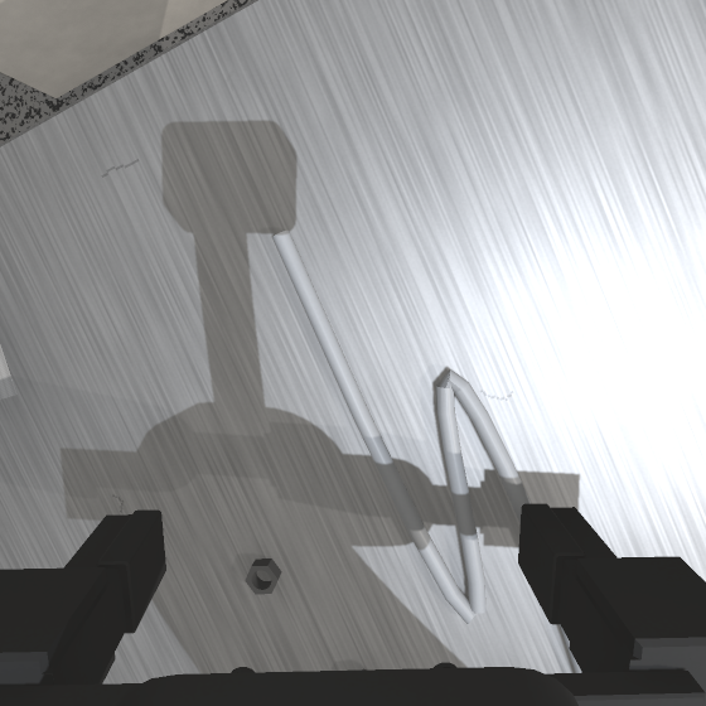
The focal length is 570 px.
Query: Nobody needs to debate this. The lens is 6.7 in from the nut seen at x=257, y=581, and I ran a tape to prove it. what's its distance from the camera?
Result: 6.7 in
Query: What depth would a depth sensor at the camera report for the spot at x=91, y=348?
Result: Around 6.7 in
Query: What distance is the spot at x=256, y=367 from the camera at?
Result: Around 6.4 in
